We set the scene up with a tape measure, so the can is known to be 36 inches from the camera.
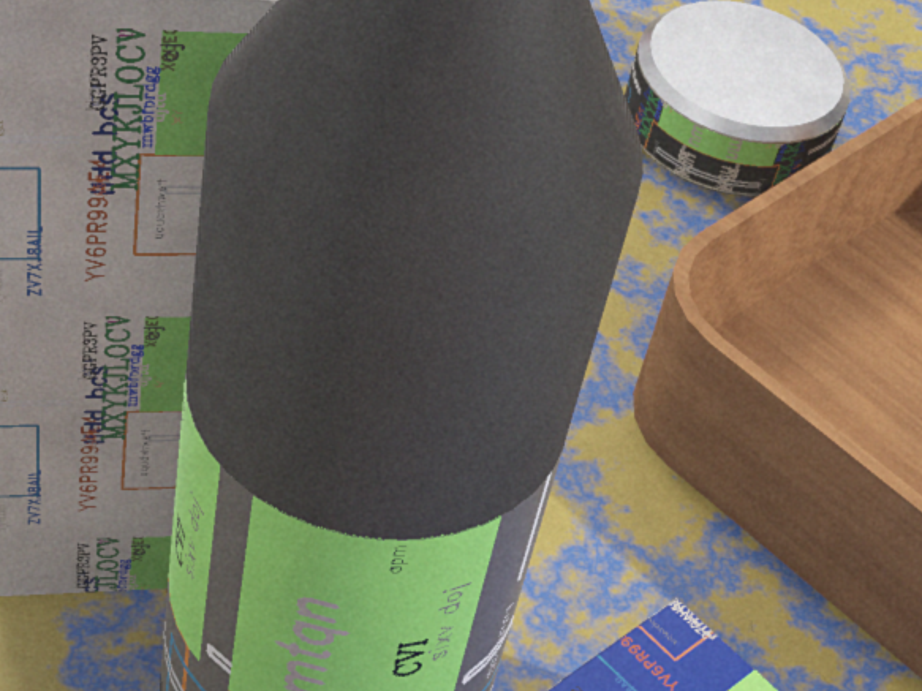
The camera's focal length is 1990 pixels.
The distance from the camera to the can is 36 inches.
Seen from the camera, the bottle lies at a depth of 18 inches.
